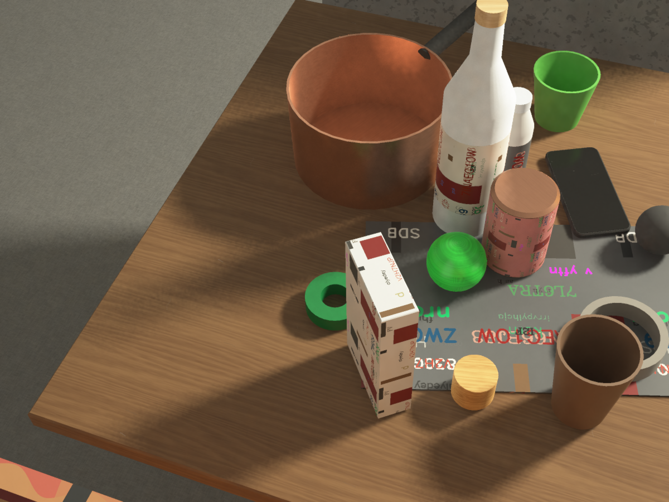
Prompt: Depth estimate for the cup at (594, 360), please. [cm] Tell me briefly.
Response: Roughly 90.2 cm.

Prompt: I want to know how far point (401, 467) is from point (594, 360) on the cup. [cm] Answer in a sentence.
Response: My estimate is 22.2 cm.

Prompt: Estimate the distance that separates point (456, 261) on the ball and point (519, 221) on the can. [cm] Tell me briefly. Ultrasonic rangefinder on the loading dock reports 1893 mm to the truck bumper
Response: About 7.9 cm, straight-line.

